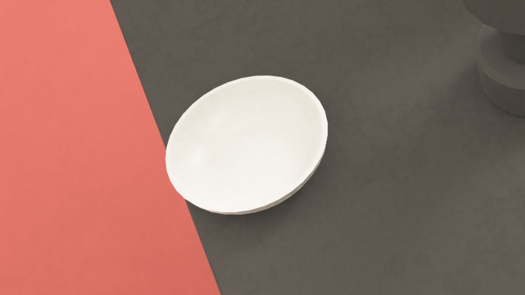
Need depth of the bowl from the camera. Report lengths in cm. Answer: 75.7 cm
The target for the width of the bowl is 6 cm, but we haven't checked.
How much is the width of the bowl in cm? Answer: 10.9 cm
